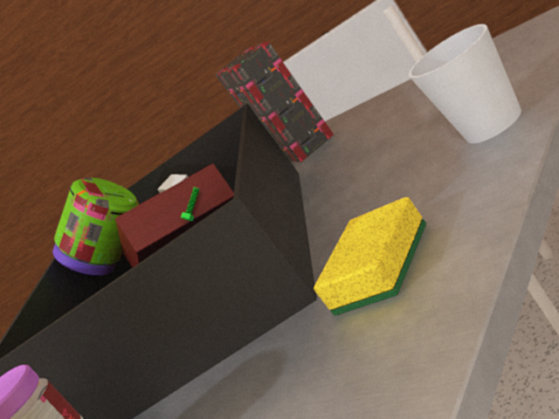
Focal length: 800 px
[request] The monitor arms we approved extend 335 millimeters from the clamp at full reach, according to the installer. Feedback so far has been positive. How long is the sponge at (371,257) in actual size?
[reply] About 116 millimeters
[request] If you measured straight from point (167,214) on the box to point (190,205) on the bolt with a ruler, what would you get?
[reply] About 31 millimeters
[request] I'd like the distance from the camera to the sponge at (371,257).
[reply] About 640 millimeters
